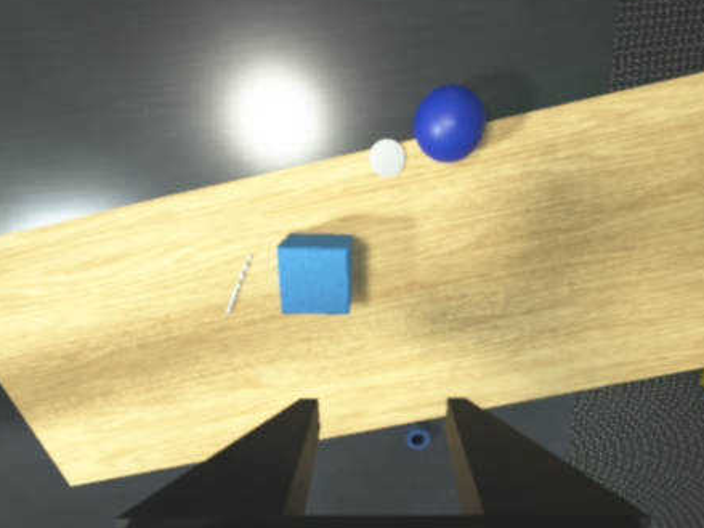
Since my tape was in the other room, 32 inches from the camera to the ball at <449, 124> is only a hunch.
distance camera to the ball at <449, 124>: 8.9 inches.
